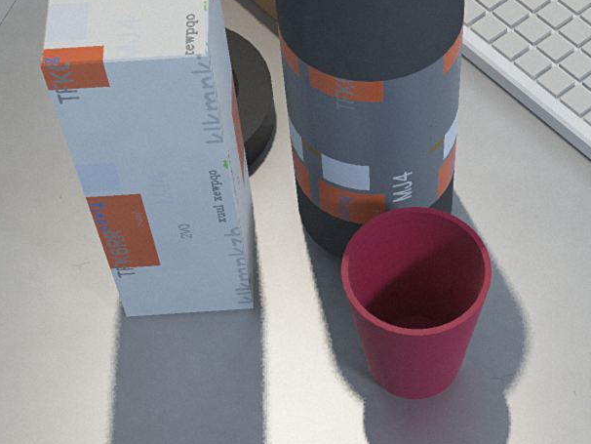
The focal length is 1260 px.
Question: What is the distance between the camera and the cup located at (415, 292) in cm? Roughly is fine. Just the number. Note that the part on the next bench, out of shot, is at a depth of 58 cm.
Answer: 65

